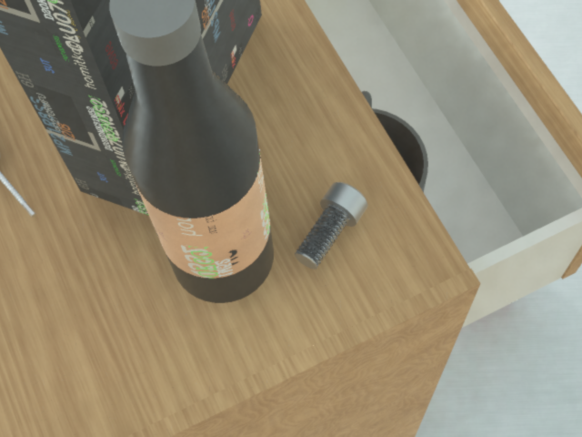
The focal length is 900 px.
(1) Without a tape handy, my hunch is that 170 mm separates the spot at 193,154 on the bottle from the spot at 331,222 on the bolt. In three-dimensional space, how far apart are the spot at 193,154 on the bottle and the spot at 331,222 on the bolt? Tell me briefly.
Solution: Just about 155 mm.
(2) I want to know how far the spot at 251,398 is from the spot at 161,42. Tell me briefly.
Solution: My estimate is 241 mm.
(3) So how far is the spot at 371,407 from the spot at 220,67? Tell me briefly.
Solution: Estimated: 283 mm.
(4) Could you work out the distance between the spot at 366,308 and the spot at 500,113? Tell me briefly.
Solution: Roughly 211 mm in a straight line.
